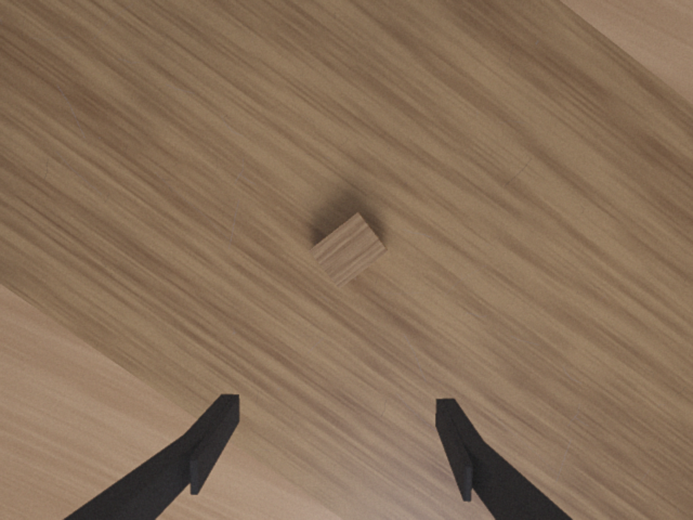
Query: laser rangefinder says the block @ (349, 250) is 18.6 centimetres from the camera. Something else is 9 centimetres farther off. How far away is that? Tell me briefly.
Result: That comes to 27.6 centimetres.
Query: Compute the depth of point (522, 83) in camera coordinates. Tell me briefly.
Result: In camera coordinates, point (522, 83) has a depth of 18.4 centimetres.
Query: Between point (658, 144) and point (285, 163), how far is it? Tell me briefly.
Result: A string stretched from point (285, 163) to point (658, 144) would measure 15.6 centimetres.
